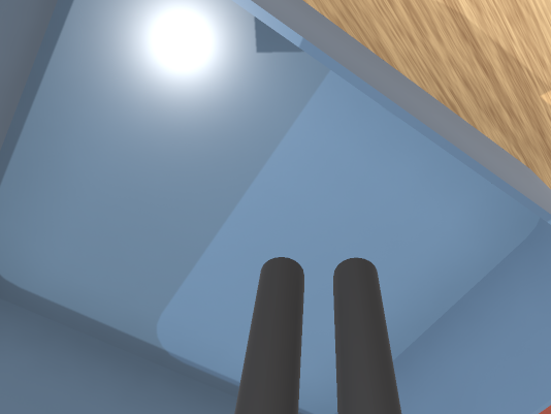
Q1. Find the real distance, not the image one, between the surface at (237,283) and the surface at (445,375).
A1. 0.112m

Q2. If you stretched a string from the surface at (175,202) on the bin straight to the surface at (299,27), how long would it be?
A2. 0.12m

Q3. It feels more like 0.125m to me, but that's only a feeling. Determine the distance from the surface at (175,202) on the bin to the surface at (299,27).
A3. 0.12m

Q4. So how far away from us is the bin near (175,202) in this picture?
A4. 0.219m

